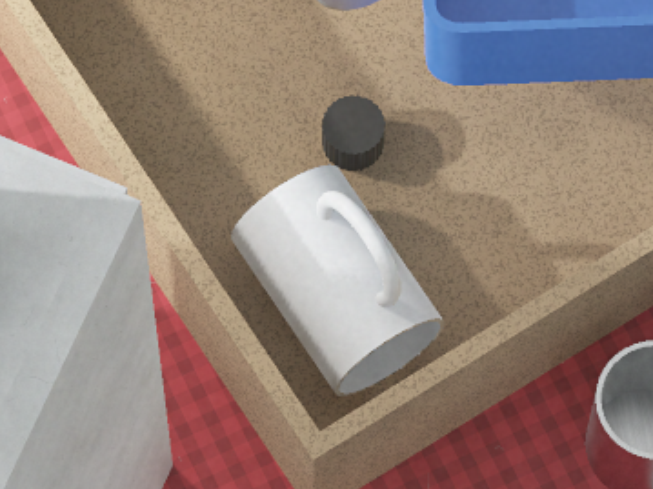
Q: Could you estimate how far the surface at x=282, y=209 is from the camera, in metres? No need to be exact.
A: 2.2 meters.
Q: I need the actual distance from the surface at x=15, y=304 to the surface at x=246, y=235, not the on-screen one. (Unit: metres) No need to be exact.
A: 0.4 meters.
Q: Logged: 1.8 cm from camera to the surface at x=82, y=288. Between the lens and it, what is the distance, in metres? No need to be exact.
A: I think there's been a mix-up: it looks like 1.8 meters, not 1.8 cm.
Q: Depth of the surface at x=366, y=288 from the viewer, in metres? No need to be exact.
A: 2.2 meters.
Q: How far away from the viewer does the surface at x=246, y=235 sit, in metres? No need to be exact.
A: 2.2 meters.
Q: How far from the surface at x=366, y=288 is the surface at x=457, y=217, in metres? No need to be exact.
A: 0.1 meters.
